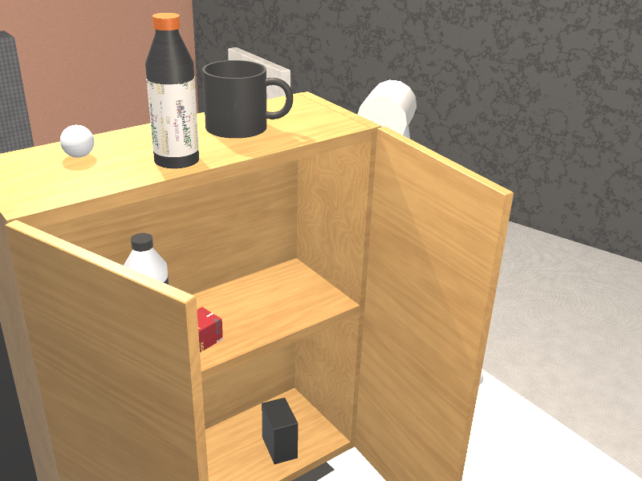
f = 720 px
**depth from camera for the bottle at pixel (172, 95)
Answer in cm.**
about 82.8 centimetres

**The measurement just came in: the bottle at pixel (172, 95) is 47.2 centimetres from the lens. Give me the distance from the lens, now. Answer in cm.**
47.2 centimetres

